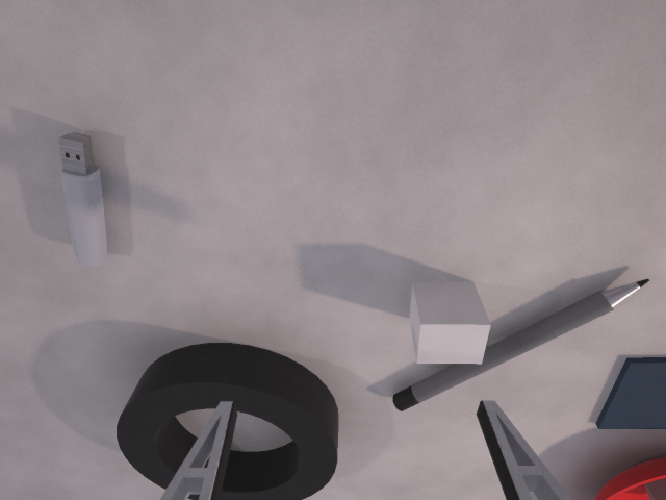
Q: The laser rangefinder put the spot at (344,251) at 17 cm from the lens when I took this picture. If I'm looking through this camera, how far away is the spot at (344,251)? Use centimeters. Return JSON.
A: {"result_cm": 17}
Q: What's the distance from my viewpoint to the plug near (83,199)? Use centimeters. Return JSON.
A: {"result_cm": 15}
